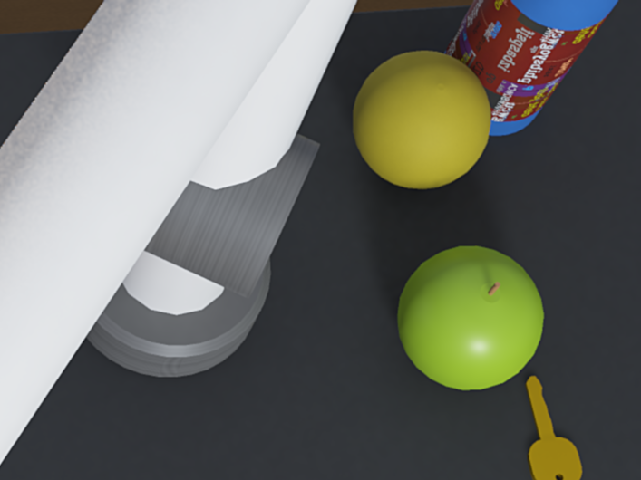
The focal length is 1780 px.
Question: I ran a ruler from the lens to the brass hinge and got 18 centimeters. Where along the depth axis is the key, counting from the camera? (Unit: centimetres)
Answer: 85 centimeters

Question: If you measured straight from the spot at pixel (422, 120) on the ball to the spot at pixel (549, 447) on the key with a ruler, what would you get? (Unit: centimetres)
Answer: 17 centimeters

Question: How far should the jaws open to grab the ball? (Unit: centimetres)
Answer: 7 centimeters

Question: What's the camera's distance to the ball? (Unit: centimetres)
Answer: 83 centimeters

